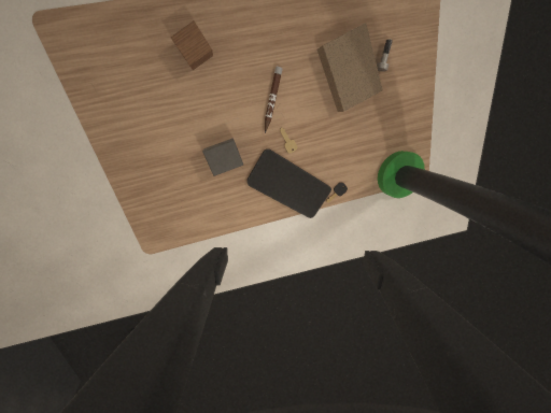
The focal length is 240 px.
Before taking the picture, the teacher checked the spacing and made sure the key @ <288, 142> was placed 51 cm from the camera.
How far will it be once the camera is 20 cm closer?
That comes to 31 cm.

